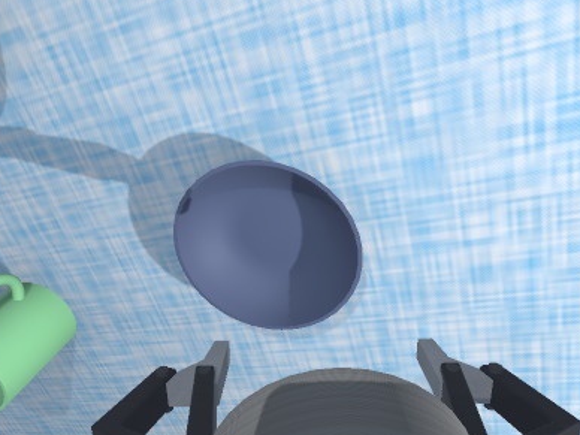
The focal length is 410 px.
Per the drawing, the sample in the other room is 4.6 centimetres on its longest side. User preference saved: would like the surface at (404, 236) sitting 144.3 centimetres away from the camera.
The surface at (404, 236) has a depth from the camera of 28.4 centimetres.
